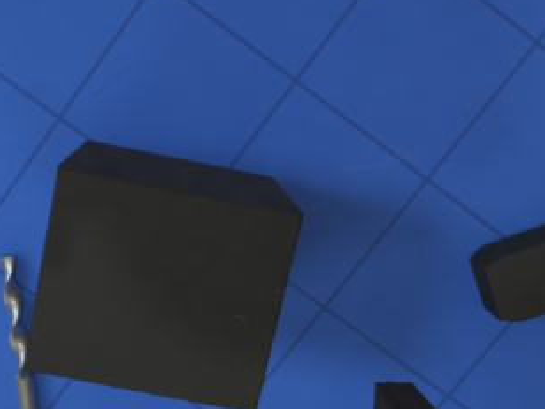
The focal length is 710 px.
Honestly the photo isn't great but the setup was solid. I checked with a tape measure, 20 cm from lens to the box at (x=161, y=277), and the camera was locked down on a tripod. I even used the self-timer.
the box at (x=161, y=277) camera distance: 20 cm.
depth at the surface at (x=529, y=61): 27 cm.
